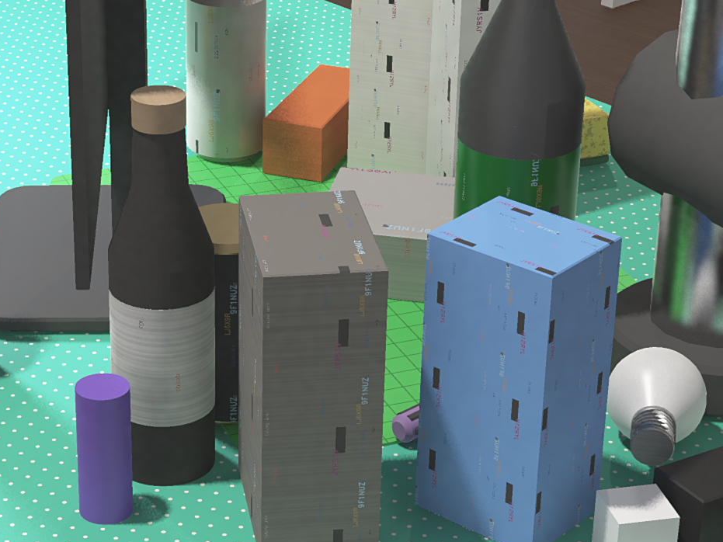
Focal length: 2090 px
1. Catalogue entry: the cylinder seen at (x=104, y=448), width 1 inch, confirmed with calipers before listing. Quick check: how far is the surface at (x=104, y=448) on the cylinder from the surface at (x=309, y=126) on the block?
16.3 inches
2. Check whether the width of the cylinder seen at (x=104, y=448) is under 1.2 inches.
Yep
